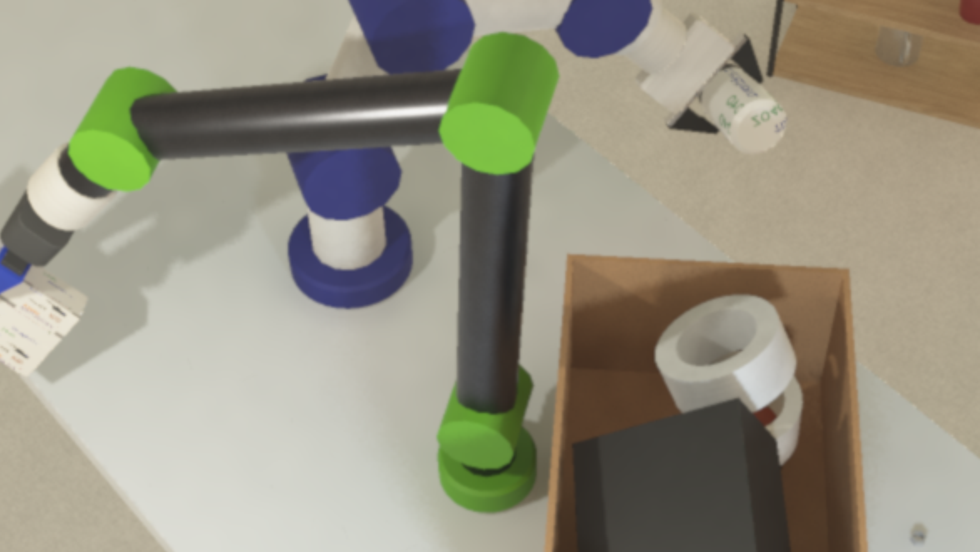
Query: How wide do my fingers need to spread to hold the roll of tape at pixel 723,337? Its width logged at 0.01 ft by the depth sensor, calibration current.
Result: 0.01 ft can't be right. It looks like about 0.4 ft.
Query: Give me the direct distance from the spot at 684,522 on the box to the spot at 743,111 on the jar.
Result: 1.8 ft
